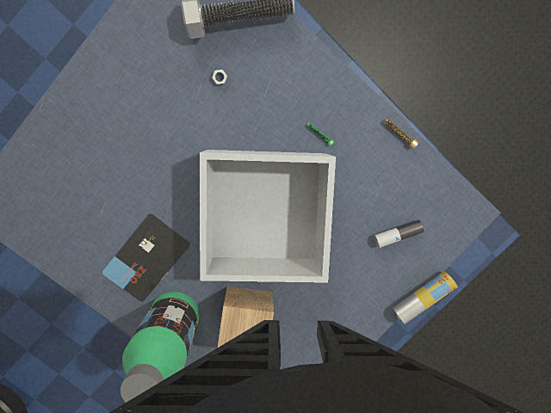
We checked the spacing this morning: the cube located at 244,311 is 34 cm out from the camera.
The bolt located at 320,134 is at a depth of 35.4 cm.
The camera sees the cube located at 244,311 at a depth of 34 cm.
